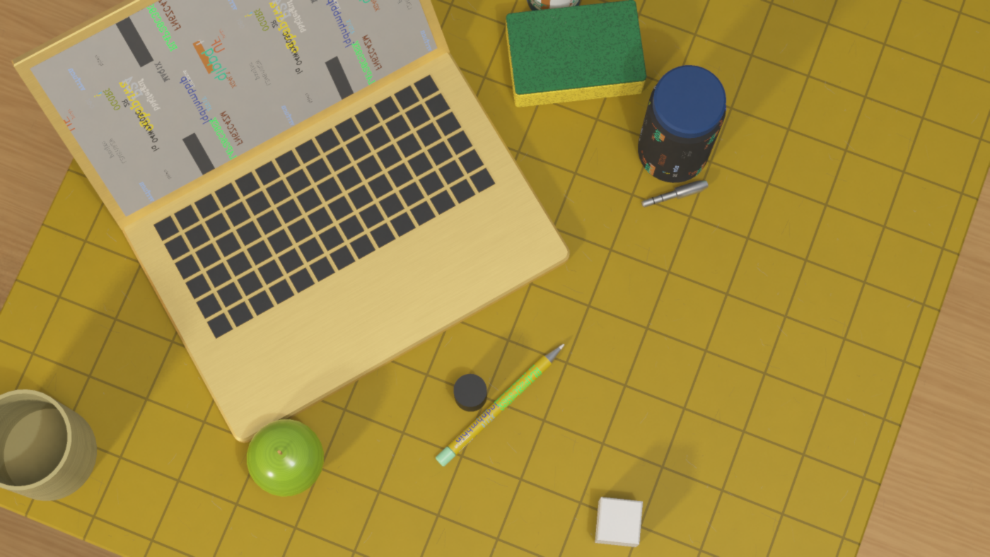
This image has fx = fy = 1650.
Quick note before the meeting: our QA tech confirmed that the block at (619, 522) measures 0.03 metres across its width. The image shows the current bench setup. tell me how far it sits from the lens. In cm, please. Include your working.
True size: about 3.0 cm (as stated)
Opposite edges: (596, 519), (640, 524)
Size in the image = sqrt((640 - 596)^2 + (524 - 519)^2) = 44 px
Depth = focal length * true size / size in the image = 1650 * 3.0 / 44 = 112.5 cm
